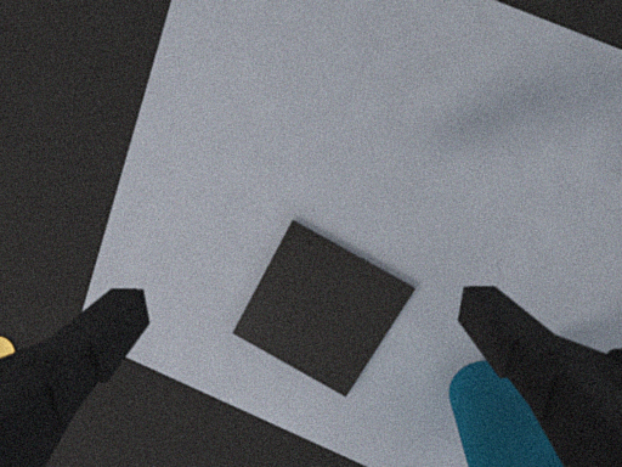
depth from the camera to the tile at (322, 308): 22.6 centimetres
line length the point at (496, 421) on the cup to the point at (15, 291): 33.5 centimetres
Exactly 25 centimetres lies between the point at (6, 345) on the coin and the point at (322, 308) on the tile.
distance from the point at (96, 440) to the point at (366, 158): 30.2 centimetres
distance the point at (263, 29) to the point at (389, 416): 26.8 centimetres
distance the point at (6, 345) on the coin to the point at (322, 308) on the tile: 25 centimetres
